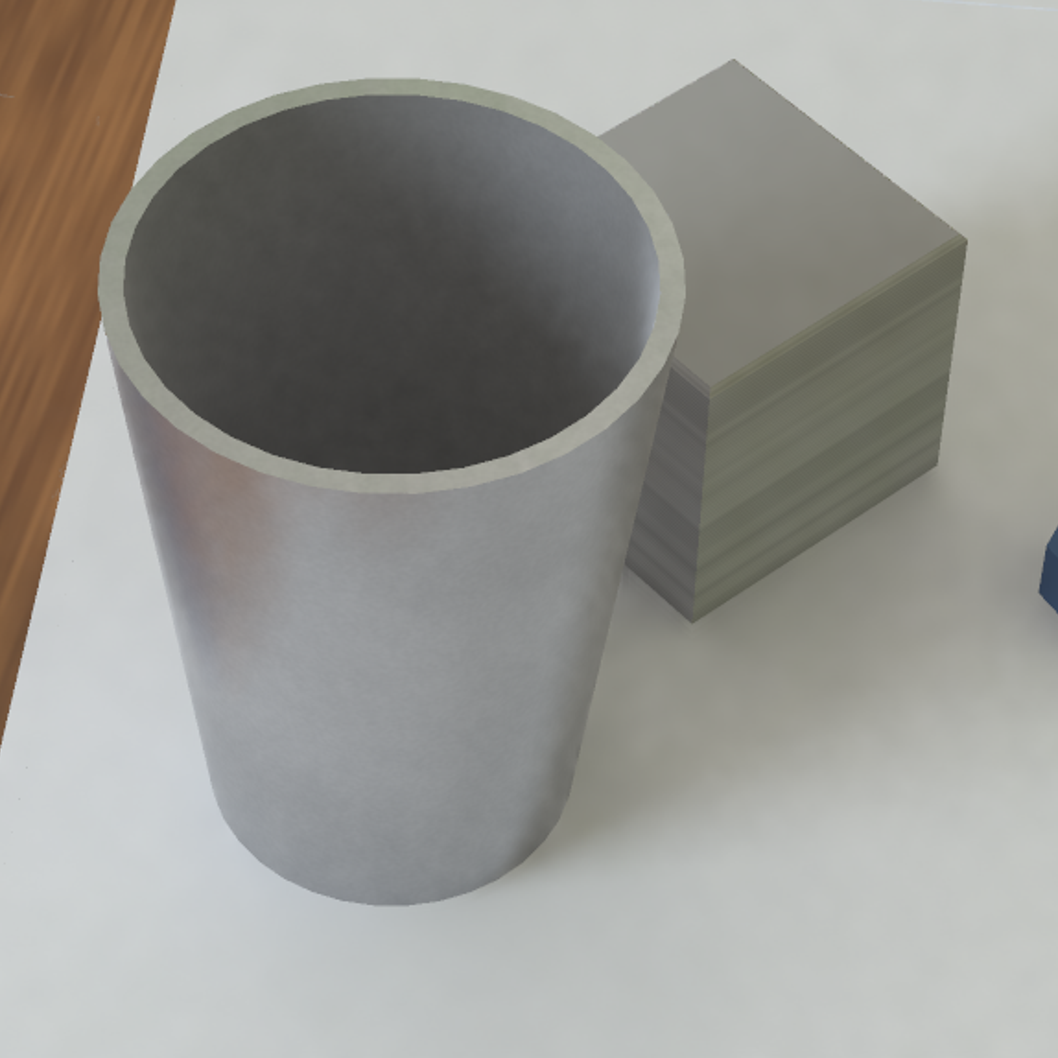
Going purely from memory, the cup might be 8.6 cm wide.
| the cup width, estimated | 6.4 cm |
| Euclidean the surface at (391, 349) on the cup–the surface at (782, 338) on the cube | 5.2 cm |
